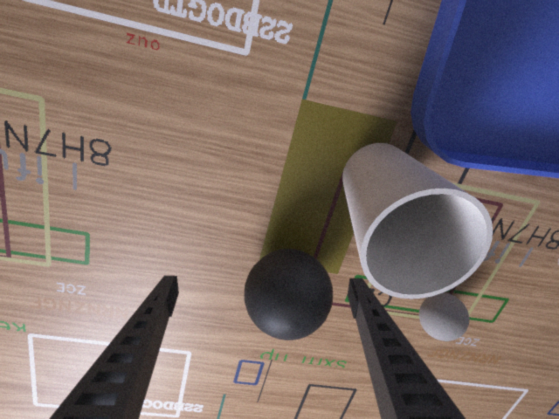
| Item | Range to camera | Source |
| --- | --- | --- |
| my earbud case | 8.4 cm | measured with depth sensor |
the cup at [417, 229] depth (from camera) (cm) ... 25.8
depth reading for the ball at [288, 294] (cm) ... 26.1
